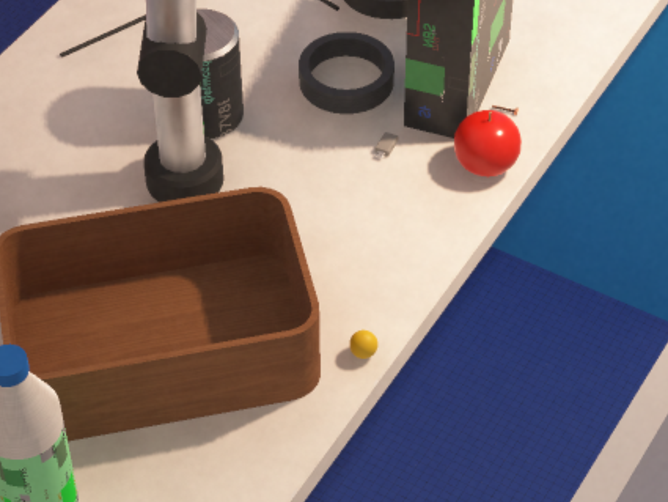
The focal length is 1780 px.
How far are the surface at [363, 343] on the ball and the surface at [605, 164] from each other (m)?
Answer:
1.05 metres.
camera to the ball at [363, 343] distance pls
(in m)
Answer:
1.54 metres.
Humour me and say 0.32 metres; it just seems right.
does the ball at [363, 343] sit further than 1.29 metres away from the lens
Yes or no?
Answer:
Yes.
